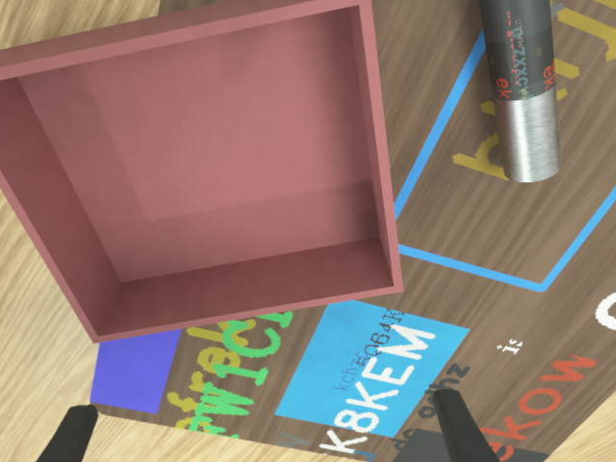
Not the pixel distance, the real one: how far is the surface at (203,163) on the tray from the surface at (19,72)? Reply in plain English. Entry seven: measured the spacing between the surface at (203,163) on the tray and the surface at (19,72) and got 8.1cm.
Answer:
I get 8.1cm.
